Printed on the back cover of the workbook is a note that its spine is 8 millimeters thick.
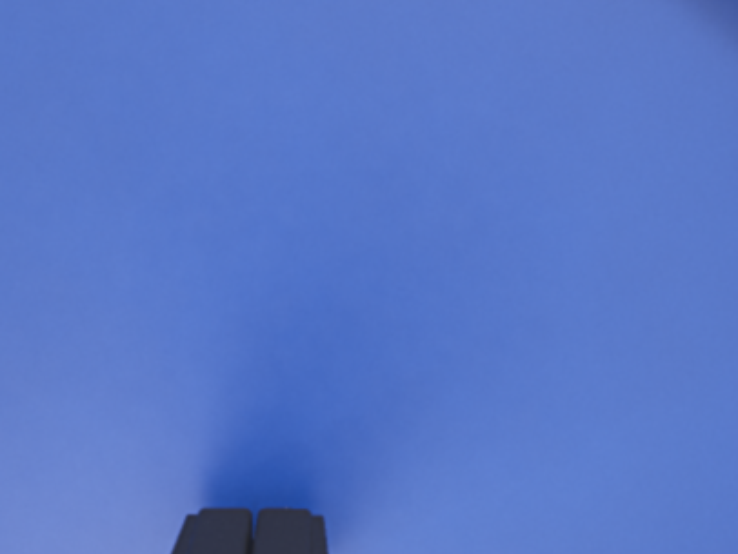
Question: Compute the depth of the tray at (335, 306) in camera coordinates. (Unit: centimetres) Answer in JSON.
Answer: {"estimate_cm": 12.6}

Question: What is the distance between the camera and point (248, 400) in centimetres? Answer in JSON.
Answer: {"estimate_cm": 12.9}

